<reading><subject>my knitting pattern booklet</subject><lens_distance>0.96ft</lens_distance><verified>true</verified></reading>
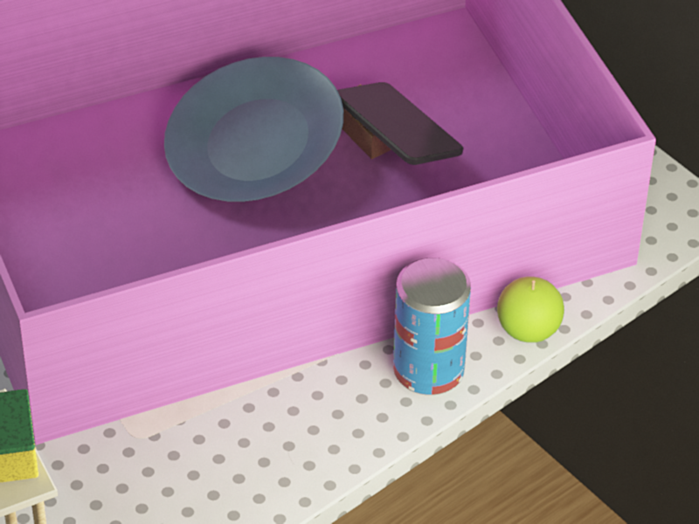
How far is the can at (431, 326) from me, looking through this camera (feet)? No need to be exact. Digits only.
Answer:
7
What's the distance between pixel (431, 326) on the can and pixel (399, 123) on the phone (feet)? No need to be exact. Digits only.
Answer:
1
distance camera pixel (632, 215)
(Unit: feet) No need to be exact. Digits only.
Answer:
8
